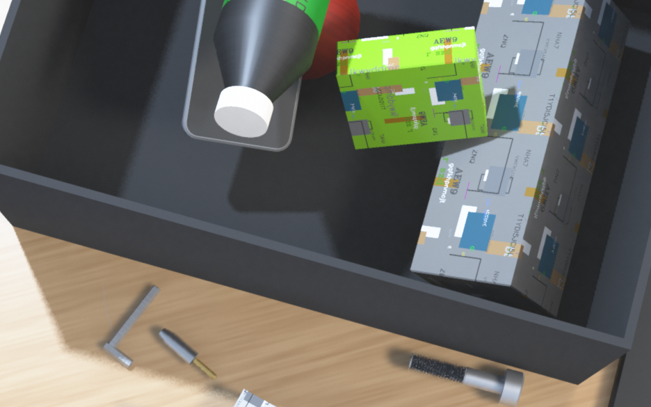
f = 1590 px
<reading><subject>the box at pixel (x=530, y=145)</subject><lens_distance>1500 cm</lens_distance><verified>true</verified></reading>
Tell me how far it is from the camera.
That 1500 cm doesn't fit this picture. I'd estimate 95.6 cm.

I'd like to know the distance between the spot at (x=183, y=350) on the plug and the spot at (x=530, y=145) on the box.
25.4 cm

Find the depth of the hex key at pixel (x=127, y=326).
101.6 cm

